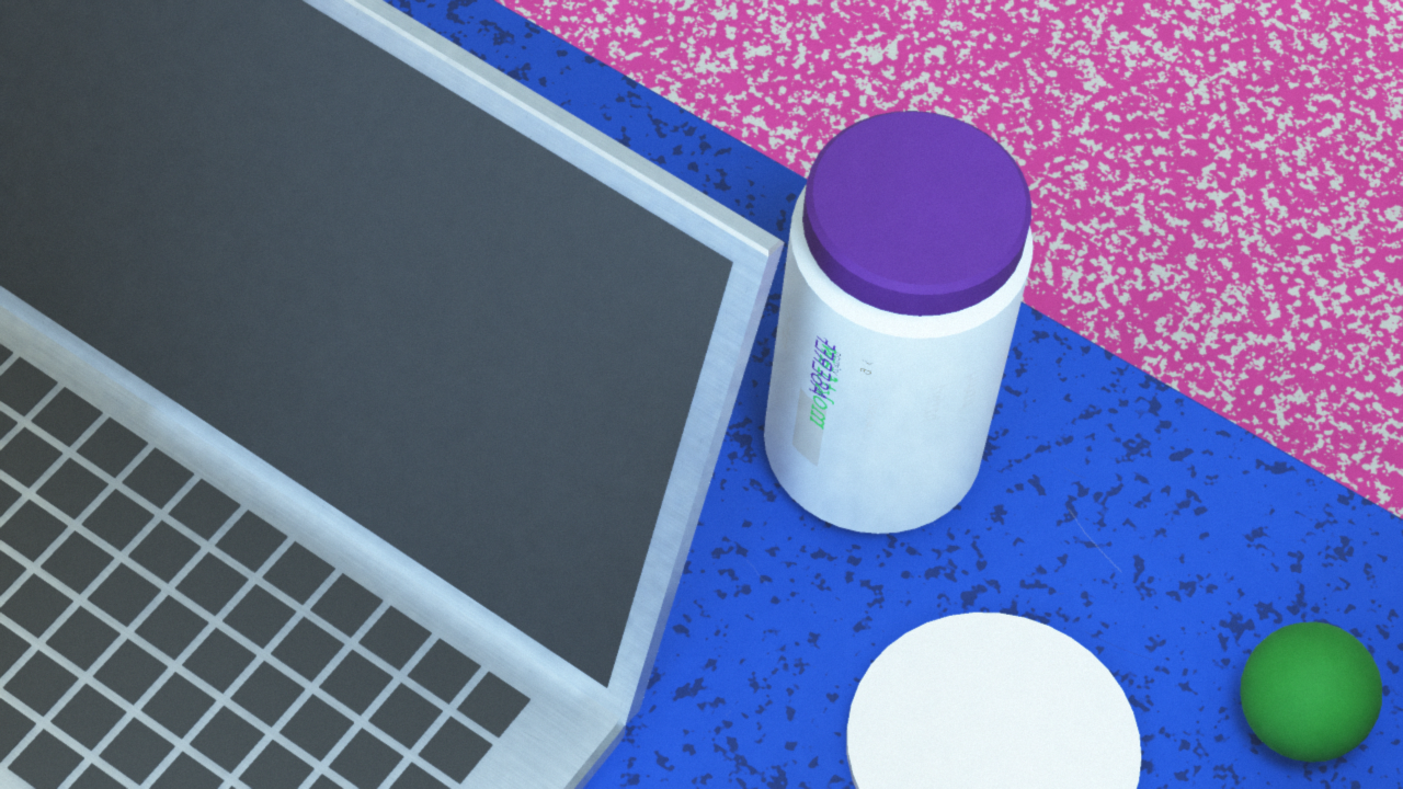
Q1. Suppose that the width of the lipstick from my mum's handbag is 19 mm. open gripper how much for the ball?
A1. ~42 mm

